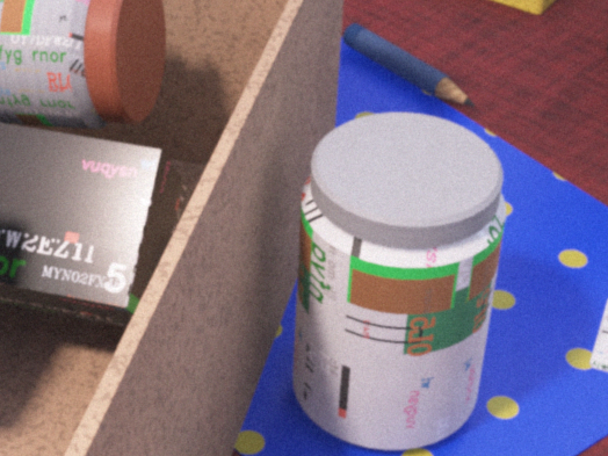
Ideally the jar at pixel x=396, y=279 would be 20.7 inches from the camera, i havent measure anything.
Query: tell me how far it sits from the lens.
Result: about 22.8 inches
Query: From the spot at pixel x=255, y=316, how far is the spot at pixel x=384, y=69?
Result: about 11.8 inches
